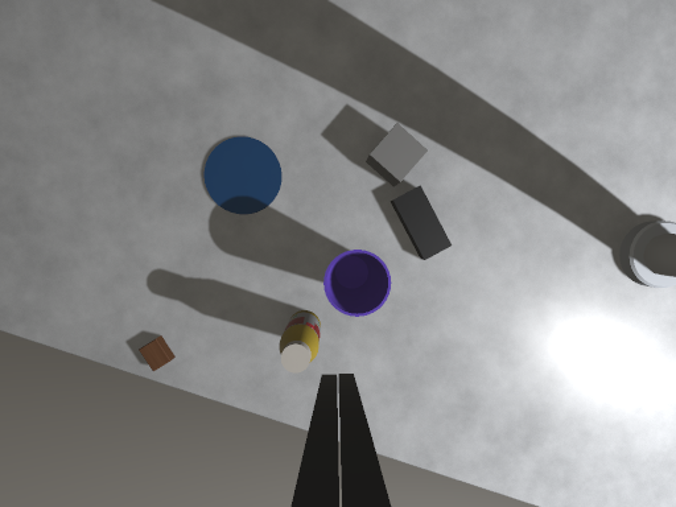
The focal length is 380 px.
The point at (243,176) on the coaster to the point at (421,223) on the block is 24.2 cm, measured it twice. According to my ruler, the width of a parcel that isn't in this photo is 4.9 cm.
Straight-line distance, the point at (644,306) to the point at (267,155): 55.9 cm.
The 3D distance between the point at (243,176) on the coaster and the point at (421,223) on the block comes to 24.2 cm.
